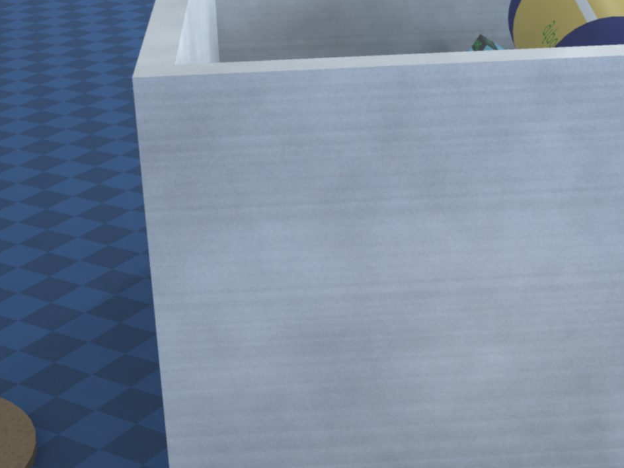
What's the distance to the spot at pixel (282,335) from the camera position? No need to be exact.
approximately 42 cm
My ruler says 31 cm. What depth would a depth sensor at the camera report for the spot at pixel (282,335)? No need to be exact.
31 cm
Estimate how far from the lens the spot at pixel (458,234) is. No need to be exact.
approximately 30 cm
